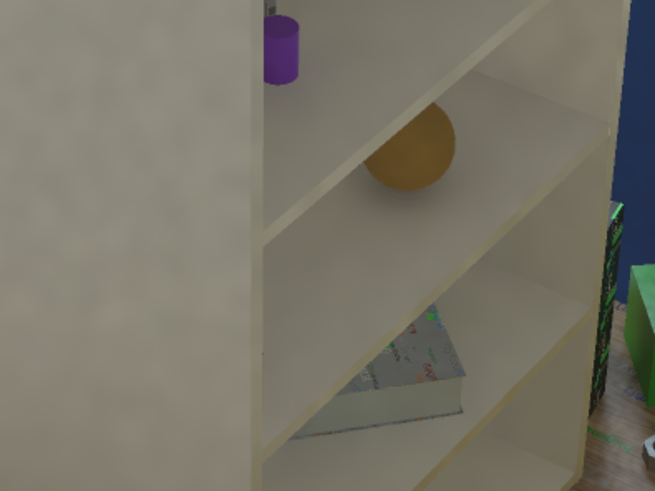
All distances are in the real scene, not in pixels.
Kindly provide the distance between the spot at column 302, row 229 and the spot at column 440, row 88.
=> 0.17 m.
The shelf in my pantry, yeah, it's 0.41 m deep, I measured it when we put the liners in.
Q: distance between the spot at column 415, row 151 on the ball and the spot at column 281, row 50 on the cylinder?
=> 0.17 m.
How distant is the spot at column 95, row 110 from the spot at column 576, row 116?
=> 0.42 m.
